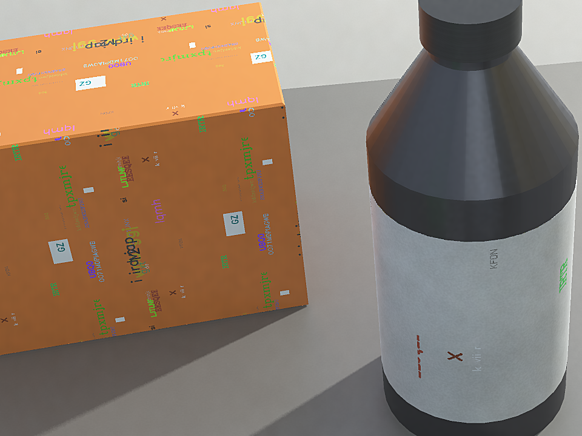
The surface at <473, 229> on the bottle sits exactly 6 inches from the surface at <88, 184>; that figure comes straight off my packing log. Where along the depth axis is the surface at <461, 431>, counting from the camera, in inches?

19 inches.

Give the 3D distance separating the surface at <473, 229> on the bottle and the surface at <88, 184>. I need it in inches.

6 inches.

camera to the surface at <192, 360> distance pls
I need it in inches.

21 inches.

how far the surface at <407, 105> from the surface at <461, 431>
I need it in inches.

5 inches.

